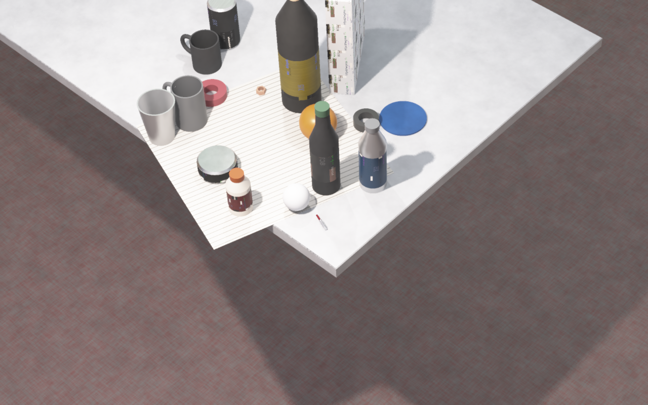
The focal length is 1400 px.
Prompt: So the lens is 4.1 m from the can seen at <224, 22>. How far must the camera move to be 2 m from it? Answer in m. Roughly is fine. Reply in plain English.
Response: That comes to 2.1 m.

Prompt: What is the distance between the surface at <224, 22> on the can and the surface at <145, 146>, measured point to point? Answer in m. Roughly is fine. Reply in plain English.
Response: It comes to 1.4 m.

